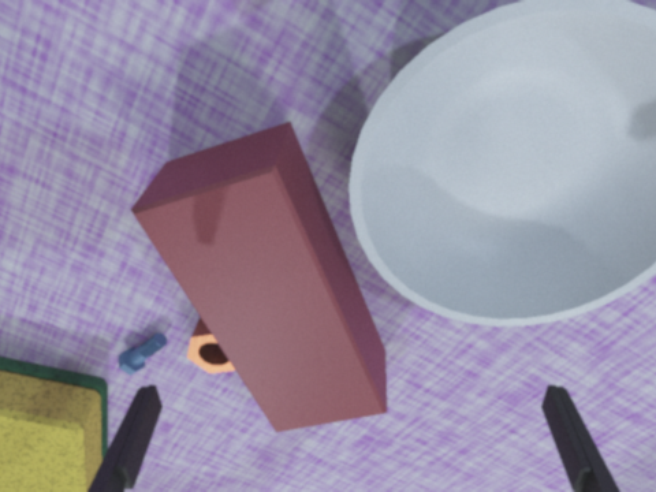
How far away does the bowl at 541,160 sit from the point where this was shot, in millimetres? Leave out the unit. 147
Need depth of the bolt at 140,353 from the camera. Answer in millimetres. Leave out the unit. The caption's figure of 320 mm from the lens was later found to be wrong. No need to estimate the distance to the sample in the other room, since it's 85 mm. 200
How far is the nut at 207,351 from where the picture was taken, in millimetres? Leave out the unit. 200
